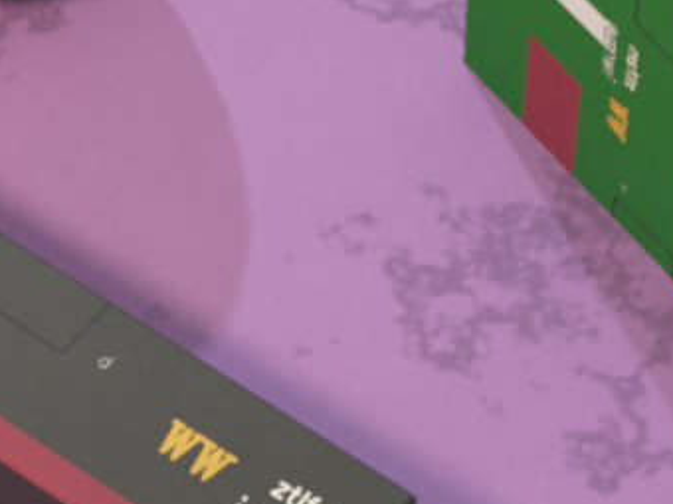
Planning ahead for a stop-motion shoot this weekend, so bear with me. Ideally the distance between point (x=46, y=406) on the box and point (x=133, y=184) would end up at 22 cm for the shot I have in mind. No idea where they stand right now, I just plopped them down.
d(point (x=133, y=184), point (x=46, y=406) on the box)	9.3 cm
